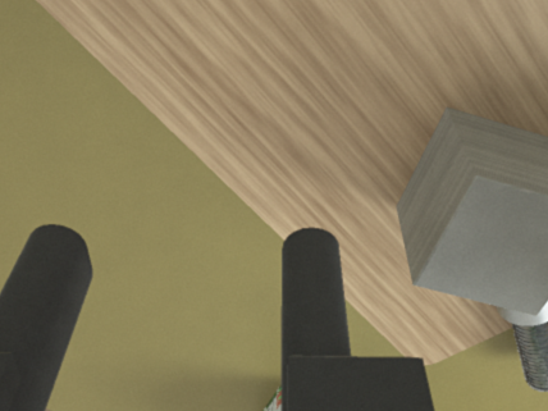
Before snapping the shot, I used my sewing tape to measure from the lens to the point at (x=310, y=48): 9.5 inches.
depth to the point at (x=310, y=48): 9.5 inches
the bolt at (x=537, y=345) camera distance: 11.9 inches
